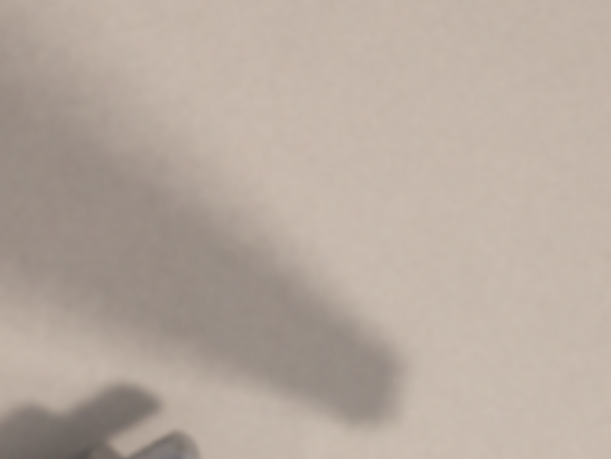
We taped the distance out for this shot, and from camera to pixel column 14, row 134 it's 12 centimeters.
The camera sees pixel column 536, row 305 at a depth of 15.6 centimeters.
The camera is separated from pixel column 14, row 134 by 12 centimeters.
